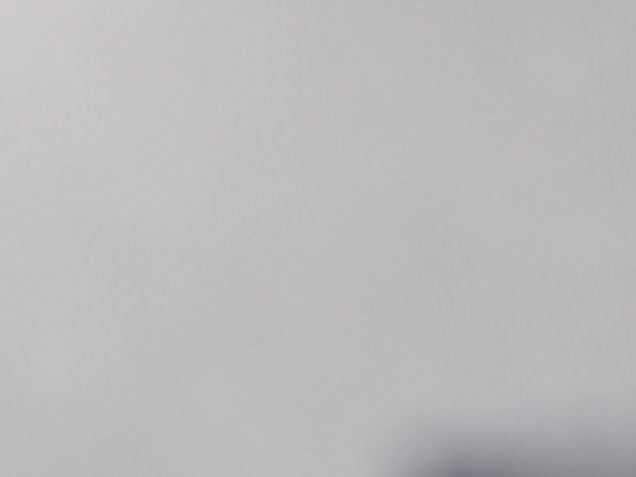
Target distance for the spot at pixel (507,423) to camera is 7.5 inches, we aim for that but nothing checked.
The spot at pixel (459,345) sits 6.1 inches from the camera.
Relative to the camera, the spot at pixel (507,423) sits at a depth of 6.2 inches.
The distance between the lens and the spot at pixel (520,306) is 6 inches.
